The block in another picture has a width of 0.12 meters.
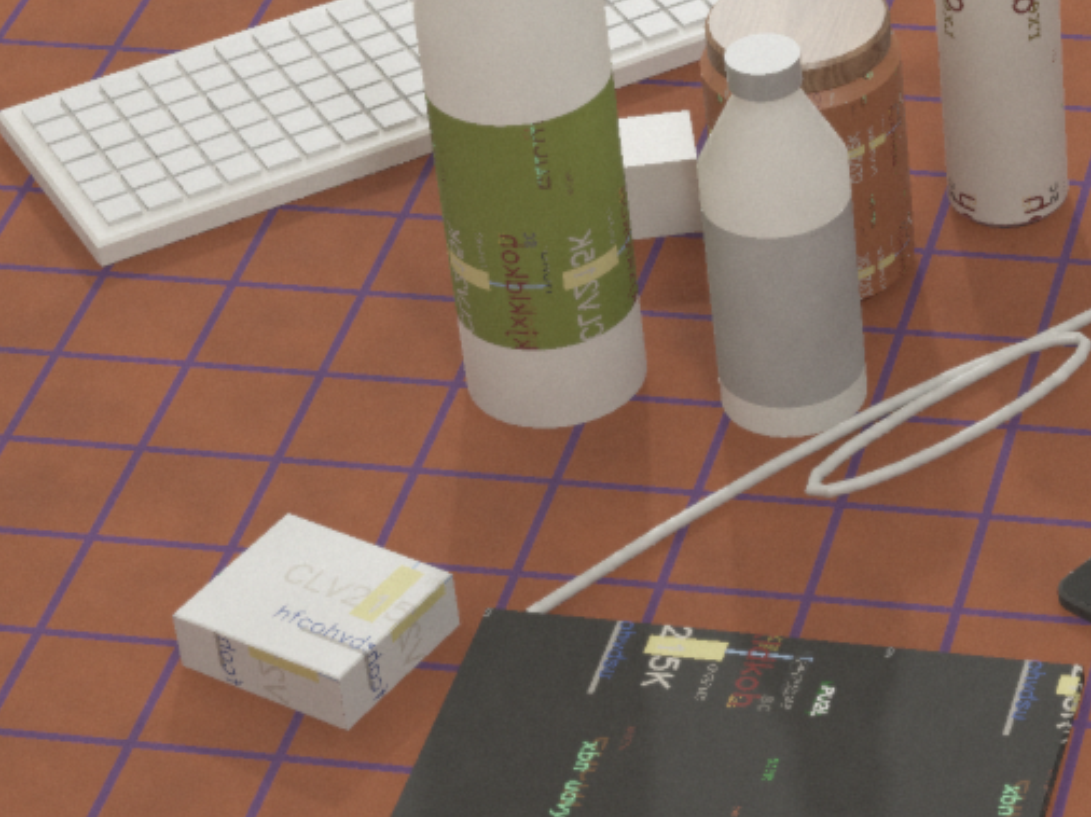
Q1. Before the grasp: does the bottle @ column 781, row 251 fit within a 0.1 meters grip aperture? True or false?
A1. True

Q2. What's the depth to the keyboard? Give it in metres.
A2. Approximately 2.05 meters

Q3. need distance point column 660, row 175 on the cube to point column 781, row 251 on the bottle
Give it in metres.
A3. Approximately 0.17 meters

